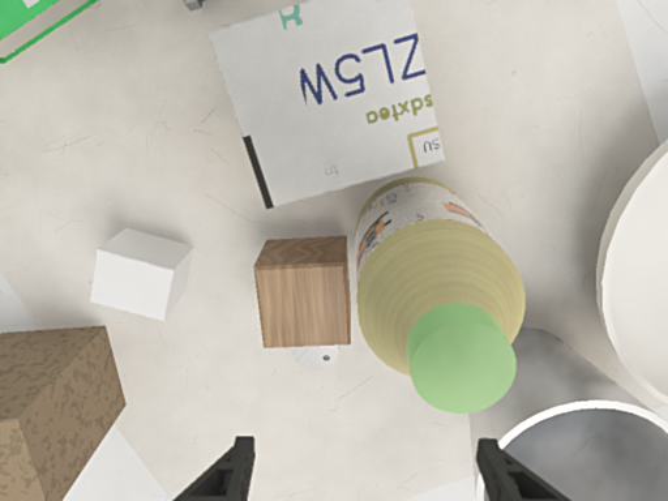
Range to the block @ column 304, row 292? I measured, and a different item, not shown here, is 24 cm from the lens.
24 cm.
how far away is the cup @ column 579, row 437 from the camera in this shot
27.9 cm.
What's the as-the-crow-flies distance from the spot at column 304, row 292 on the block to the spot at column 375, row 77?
10.1 cm.
